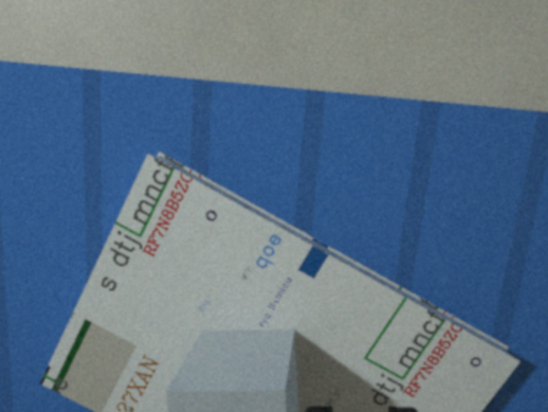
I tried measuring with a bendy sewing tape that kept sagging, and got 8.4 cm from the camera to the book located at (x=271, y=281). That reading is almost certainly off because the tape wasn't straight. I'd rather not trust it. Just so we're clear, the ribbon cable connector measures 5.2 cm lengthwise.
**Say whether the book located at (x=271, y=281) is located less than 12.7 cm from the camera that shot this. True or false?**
false

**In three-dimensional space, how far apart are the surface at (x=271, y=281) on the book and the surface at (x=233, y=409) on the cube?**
6.5 cm

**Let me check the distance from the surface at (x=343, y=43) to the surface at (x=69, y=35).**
14.3 cm

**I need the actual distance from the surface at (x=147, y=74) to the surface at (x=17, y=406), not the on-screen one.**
22.7 cm

